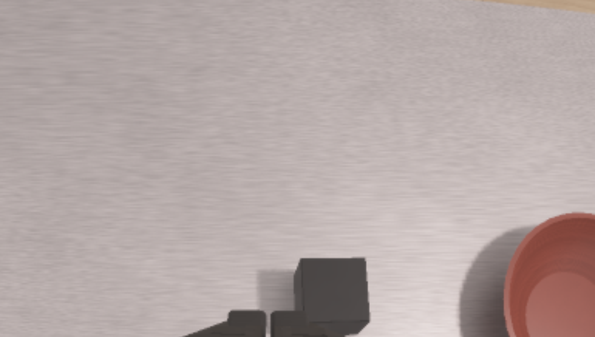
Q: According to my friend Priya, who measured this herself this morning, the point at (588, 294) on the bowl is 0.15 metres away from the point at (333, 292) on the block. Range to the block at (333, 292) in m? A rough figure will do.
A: Approx. 0.3 metres
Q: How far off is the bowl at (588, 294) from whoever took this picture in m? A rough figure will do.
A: Approx. 0.35 metres
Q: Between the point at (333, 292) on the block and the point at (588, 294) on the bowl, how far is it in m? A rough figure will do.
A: 0.15 metres
